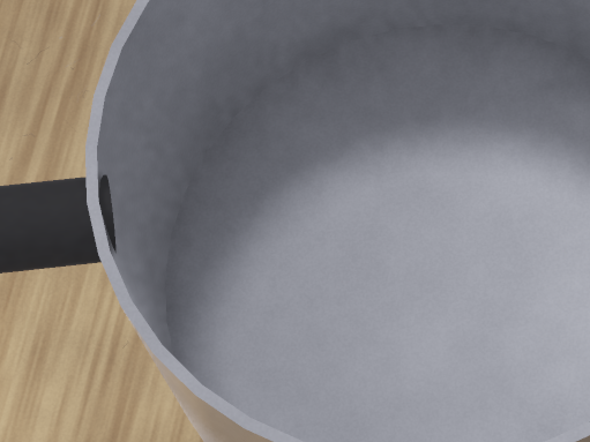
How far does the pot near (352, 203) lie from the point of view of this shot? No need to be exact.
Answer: 0.64 meters.
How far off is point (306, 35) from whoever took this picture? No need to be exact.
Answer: 0.65 meters.
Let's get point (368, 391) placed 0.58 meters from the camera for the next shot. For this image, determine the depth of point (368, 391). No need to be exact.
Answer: 0.62 meters.
